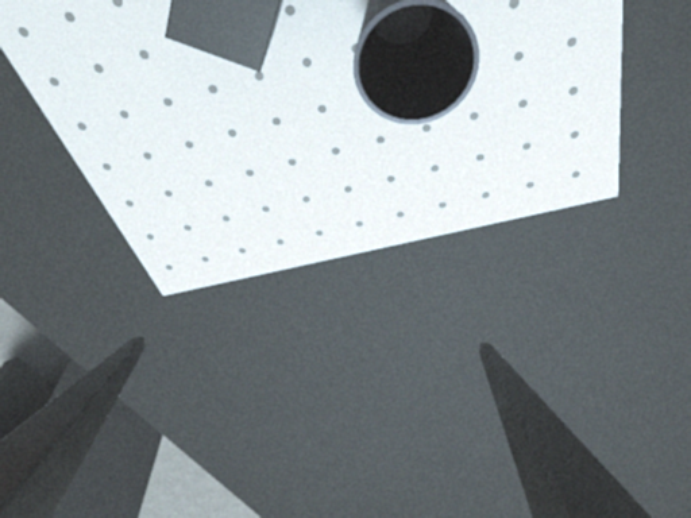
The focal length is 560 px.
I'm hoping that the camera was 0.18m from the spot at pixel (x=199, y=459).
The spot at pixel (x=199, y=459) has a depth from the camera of 0.761m.
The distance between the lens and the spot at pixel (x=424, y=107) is 0.342m.
